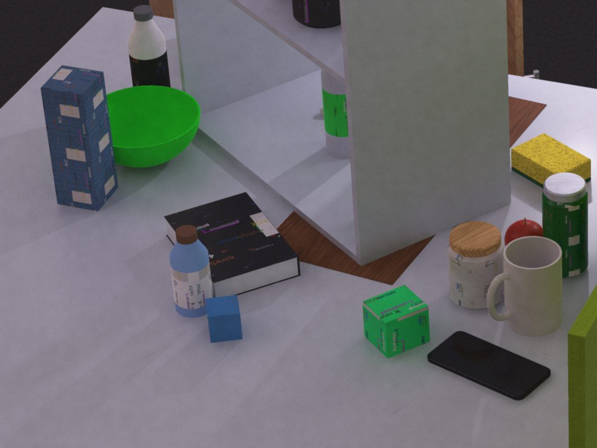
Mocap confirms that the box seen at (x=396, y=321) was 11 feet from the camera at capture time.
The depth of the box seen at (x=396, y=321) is 11 feet.
